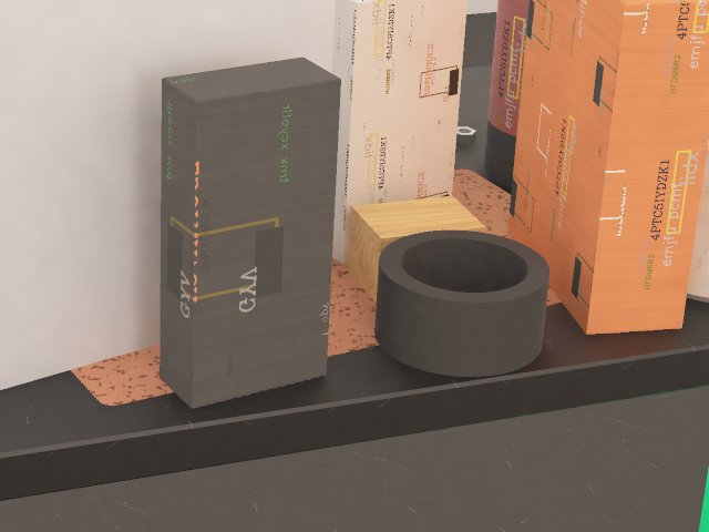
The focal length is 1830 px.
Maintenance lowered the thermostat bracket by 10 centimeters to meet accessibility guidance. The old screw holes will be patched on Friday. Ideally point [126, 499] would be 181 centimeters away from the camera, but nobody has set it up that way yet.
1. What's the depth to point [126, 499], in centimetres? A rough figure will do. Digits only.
222
